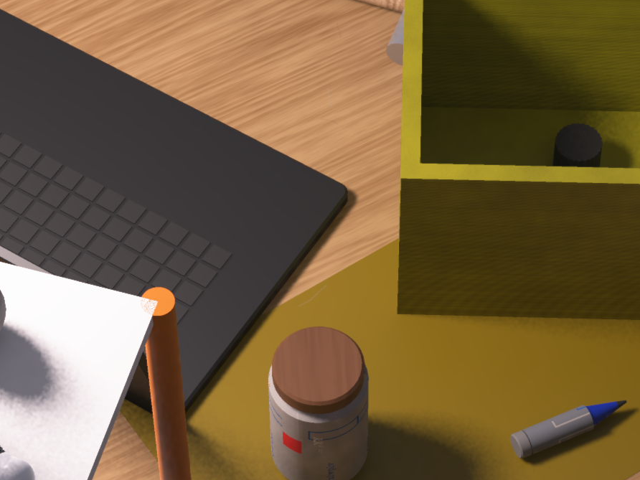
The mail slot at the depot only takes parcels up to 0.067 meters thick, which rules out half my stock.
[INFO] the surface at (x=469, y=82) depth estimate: 2.13 meters
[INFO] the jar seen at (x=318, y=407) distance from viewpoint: 1.88 meters
